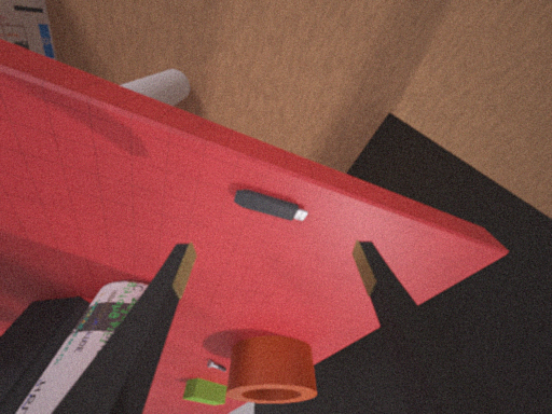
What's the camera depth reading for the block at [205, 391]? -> About 16 inches
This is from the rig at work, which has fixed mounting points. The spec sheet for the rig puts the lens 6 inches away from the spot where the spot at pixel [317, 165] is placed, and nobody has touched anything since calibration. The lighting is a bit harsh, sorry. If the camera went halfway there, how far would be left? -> 3 inches
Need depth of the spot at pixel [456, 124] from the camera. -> About 35 inches
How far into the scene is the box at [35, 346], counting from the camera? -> About 7 inches
